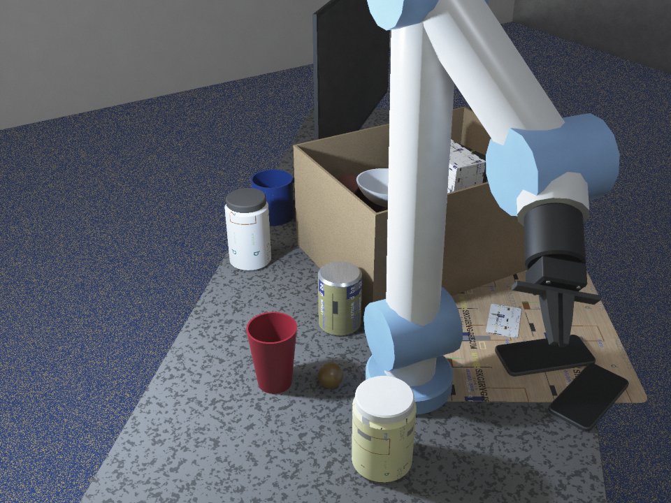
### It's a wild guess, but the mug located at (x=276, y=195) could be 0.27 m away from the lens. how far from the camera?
The depth of the mug located at (x=276, y=195) is 1.55 m.

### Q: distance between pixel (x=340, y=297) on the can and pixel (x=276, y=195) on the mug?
The direct distance between pixel (x=340, y=297) on the can and pixel (x=276, y=195) on the mug works out to 0.396 m.

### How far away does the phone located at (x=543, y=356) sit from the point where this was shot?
In camera coordinates, the phone located at (x=543, y=356) has a depth of 1.219 m.

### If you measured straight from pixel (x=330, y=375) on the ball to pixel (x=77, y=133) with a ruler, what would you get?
Pixel (x=330, y=375) on the ball and pixel (x=77, y=133) are 2.769 m apart.

